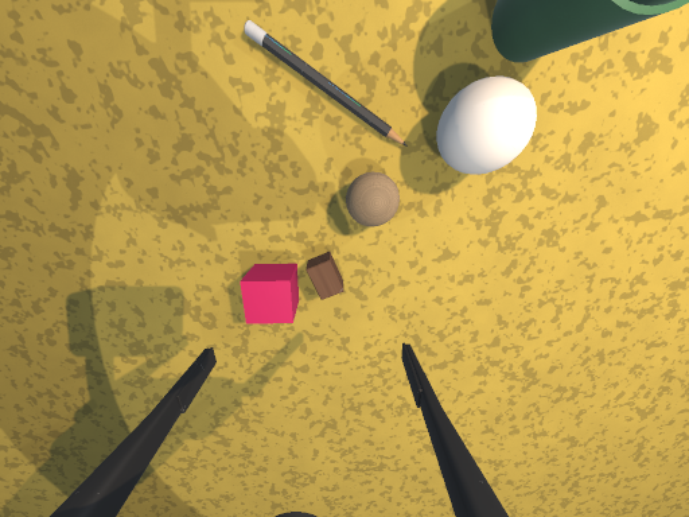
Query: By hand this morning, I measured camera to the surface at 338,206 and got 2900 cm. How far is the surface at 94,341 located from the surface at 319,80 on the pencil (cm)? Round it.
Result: 31 cm
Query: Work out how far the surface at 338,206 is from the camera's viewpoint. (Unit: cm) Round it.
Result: It looks closer to 20 cm, so I'd double-check that 2900 cm.
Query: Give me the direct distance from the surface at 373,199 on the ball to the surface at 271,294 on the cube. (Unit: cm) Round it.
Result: 10 cm
